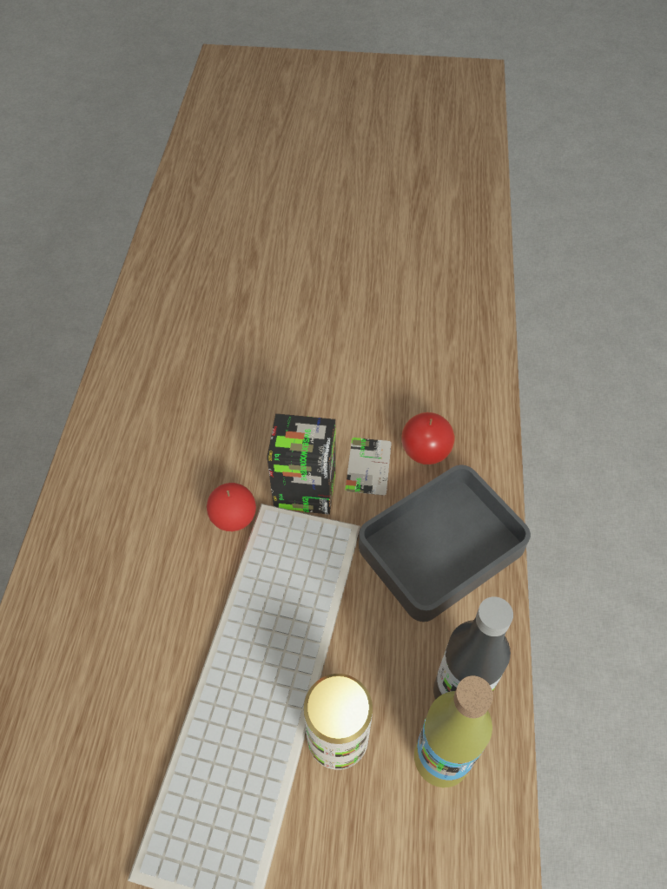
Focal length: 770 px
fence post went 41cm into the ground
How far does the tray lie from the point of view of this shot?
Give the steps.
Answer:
Actual span ≈ 18.3 cm
Endpoints: (383, 582), (501, 498)
Span in pixels = √((501 - 383)² + (582 - 498)²) = 145 px
Distance from the camera = focal length · actual span / span in pixels = 770 · 18.3 / 145 = 97.2 cm
